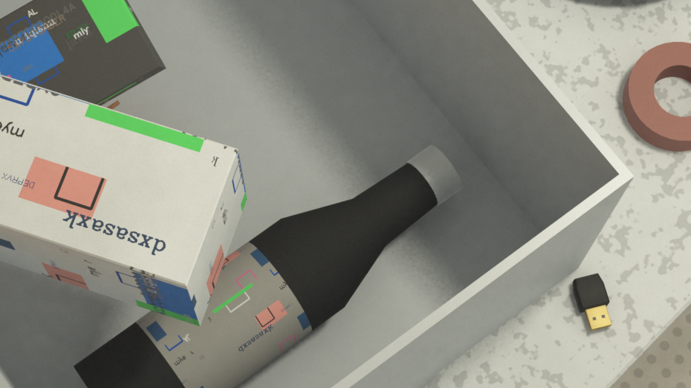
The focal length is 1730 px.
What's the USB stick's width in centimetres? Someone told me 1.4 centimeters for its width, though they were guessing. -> About 1.8 centimeters.
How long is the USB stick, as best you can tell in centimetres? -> About 3 centimeters.
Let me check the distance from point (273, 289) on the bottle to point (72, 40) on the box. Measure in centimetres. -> About 16.8 centimeters.
